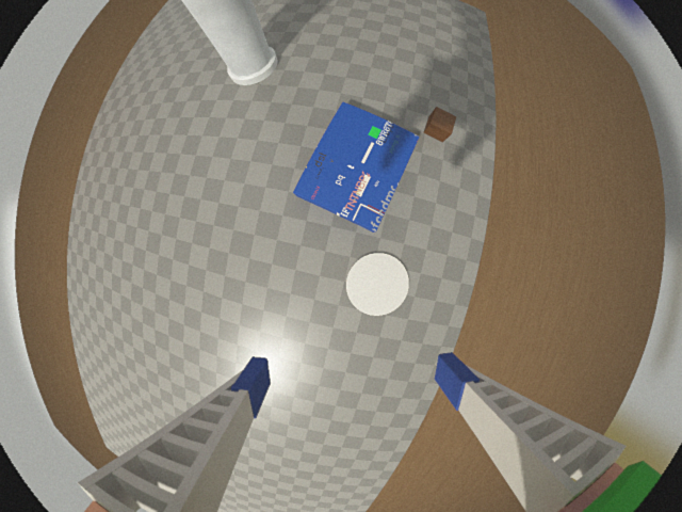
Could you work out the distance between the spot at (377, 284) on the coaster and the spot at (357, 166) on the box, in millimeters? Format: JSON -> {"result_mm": 165}
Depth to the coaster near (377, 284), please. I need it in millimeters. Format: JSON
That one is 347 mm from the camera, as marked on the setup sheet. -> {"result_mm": 347}
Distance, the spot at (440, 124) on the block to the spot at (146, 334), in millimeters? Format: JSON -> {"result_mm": 644}
